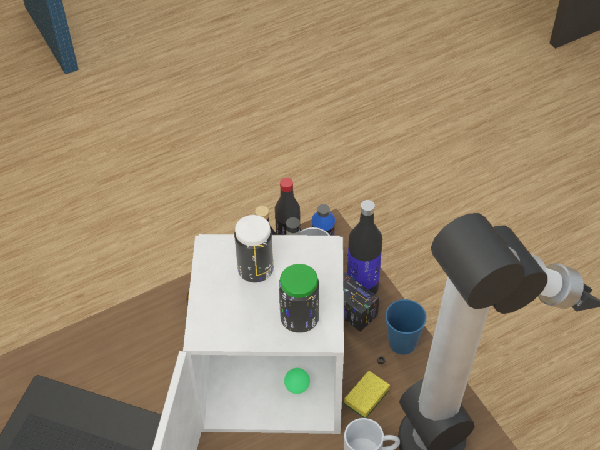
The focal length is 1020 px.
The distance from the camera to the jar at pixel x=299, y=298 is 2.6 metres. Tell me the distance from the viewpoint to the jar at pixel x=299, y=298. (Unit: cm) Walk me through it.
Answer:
Depth = 260.0 cm, as given
So the depth is 260.0 cm.
